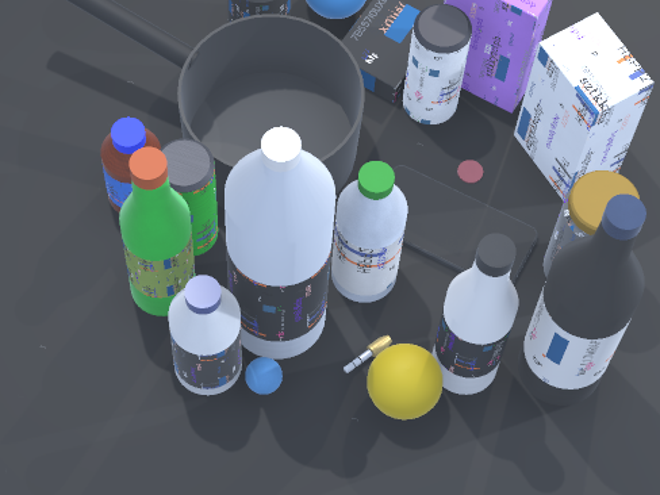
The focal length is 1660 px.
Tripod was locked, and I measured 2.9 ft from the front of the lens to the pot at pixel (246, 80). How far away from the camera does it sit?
Depth: 2.9 ft.
